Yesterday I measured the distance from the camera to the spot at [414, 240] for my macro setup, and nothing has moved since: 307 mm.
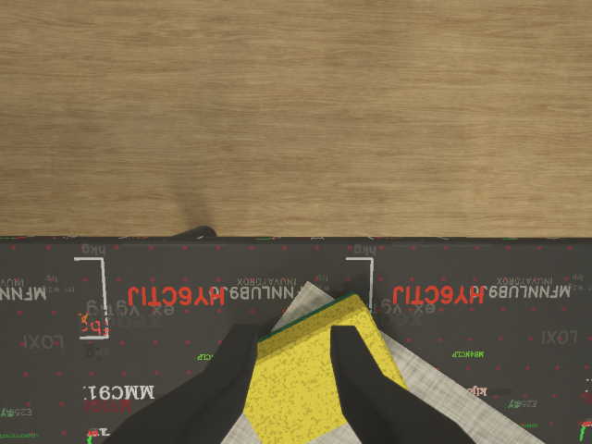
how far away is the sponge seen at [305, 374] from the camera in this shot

253 mm.

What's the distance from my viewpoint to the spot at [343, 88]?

1280 mm.

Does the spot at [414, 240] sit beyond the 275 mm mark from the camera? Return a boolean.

True

